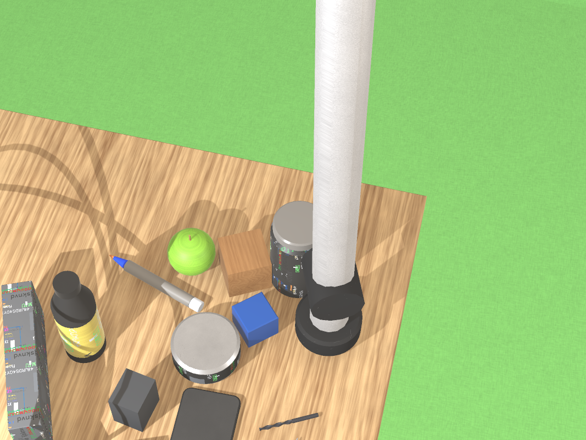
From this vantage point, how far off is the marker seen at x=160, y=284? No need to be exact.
About 53 inches.

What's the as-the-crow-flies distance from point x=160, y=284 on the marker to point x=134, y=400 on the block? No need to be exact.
About 7 inches.

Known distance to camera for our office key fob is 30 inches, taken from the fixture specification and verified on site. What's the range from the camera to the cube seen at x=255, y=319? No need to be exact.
About 51 inches.

